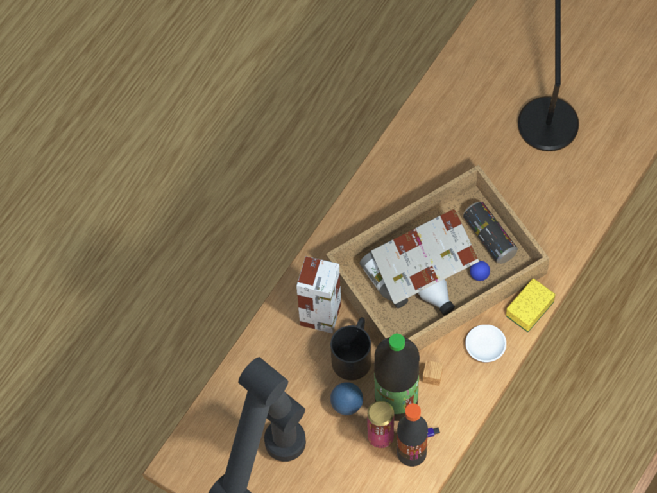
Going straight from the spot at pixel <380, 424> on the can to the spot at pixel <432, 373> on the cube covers 0.2m.
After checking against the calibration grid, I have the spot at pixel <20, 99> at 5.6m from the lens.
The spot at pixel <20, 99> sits 5.6m from the camera.
